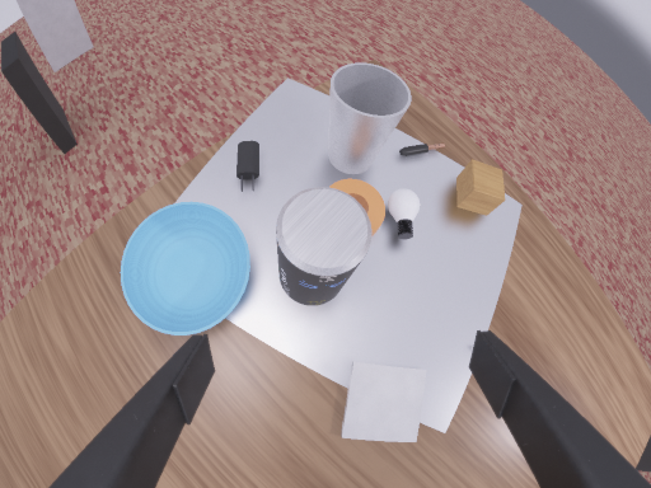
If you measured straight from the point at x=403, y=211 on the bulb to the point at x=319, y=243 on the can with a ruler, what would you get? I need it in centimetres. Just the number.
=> 15.4
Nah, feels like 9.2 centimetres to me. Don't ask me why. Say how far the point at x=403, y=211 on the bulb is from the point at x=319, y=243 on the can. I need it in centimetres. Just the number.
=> 15.4
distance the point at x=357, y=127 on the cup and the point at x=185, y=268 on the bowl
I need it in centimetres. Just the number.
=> 22
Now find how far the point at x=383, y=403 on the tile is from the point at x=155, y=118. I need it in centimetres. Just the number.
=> 176.3
